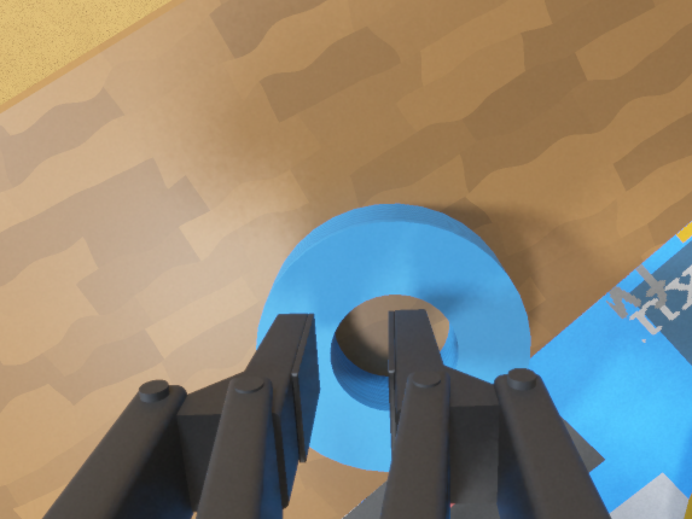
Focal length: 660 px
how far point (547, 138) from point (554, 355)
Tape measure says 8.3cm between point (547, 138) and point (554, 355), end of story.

8.3cm

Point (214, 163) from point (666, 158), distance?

15.7cm

